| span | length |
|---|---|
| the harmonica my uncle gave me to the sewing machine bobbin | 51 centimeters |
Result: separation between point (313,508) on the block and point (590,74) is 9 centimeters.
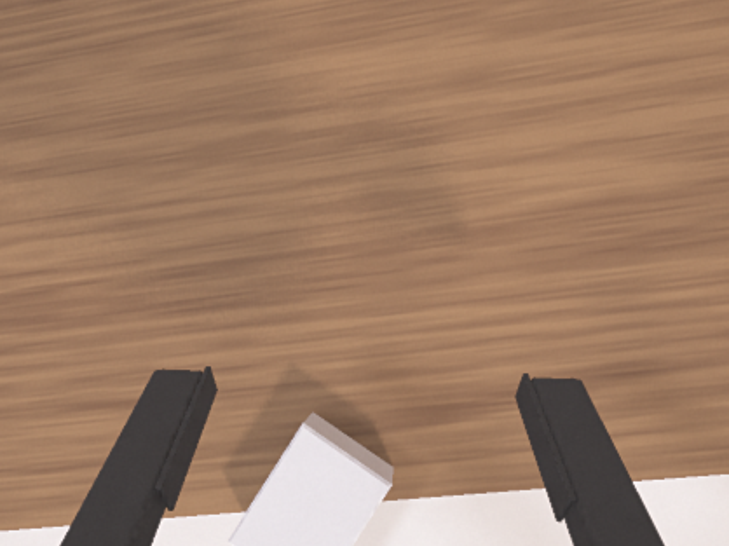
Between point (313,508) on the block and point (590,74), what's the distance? 9 centimeters
